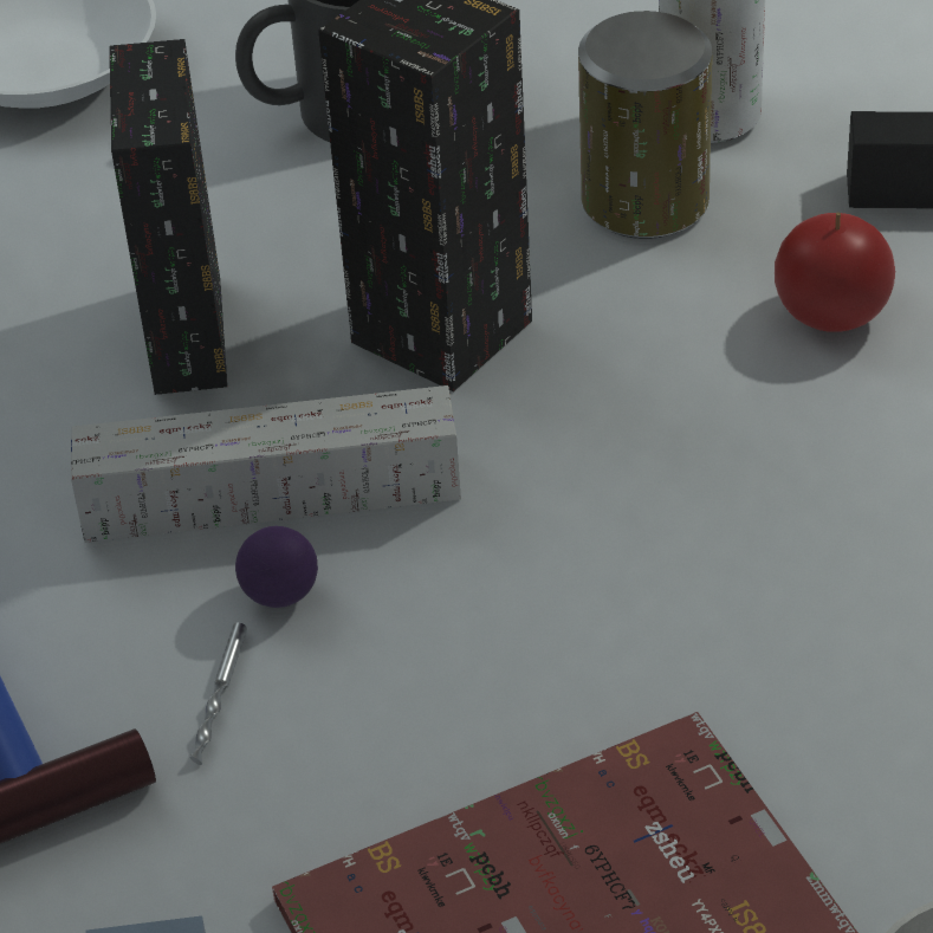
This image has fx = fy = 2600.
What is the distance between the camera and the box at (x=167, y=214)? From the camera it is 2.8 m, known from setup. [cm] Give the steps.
Distance ≈ 280.0 cm, as given
So the depth is 280.0 cm.
